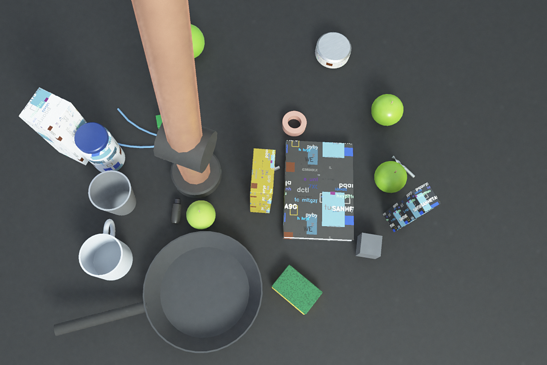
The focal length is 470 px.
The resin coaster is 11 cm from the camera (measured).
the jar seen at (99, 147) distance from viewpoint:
92.9 cm.
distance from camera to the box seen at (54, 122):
87.7 cm.
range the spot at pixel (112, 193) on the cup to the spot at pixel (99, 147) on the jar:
13.9 cm.
